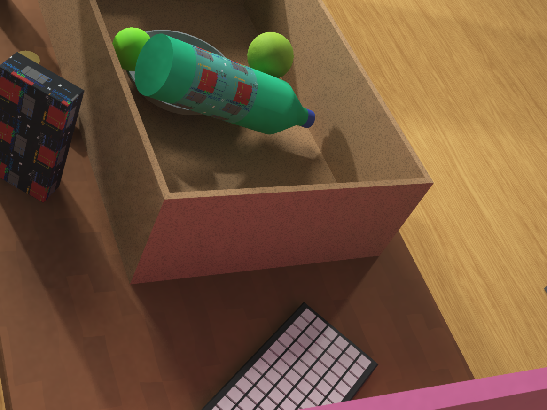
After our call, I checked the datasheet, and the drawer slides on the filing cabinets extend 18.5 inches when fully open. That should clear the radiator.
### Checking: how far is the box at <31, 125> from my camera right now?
39.4 inches

